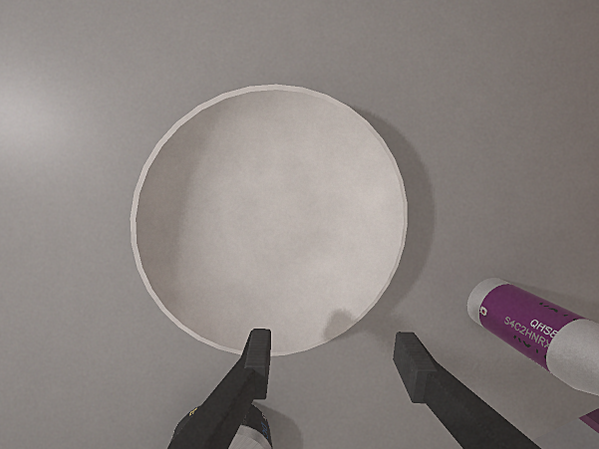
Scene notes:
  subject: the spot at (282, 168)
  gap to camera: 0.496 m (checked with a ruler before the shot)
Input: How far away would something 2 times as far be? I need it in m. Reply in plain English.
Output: That would be 0.992 m.
